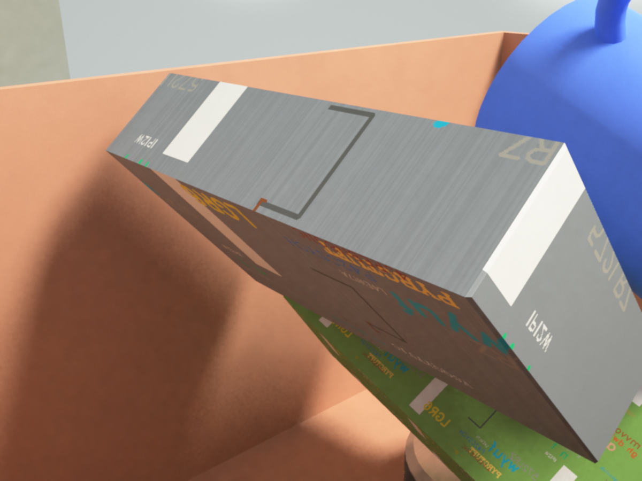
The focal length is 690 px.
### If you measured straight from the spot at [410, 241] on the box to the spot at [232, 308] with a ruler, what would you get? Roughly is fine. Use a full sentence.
The distance from the spot at [410, 241] on the box to the spot at [232, 308] is 22 centimetres.

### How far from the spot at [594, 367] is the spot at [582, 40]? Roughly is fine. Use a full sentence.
The spot at [582, 40] and the spot at [594, 367] are 12 centimetres apart.

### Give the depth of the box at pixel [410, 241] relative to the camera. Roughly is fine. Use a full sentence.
The camera is separated from the box at pixel [410, 241] by 15 centimetres.

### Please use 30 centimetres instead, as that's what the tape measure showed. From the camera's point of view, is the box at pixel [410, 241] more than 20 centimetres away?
yes

